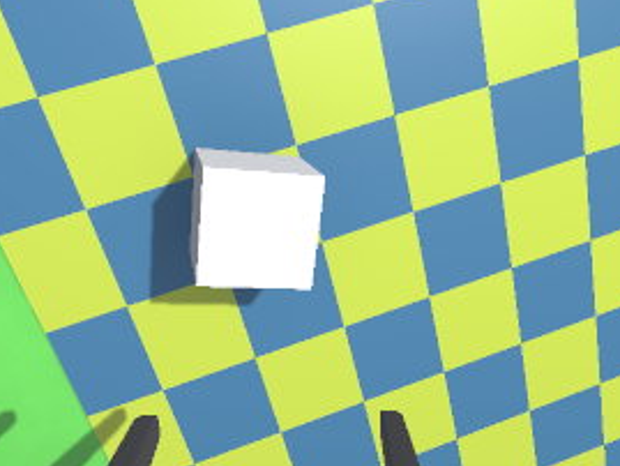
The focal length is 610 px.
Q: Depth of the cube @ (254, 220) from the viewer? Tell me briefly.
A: Maybe 8.1in.
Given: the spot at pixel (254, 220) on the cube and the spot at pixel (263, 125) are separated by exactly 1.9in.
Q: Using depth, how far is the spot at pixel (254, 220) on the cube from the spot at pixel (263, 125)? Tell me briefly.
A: 1.9in, as you mentioned.
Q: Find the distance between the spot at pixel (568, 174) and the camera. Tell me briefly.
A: 10.7in from the camera.
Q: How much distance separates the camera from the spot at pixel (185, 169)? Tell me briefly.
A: The depth is 9.2in.
